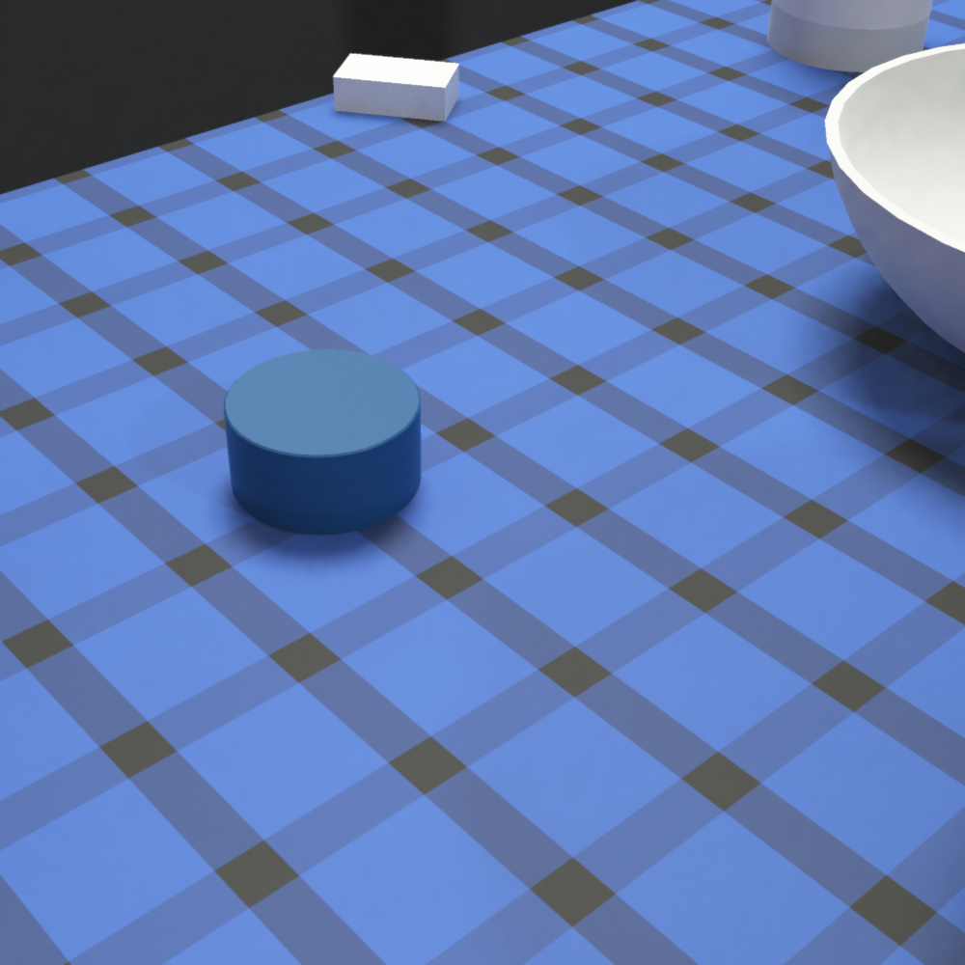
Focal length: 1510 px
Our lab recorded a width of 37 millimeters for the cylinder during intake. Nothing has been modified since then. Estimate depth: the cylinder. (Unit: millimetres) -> 284
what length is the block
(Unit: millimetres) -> 37
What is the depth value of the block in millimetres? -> 450
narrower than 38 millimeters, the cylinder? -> Yep
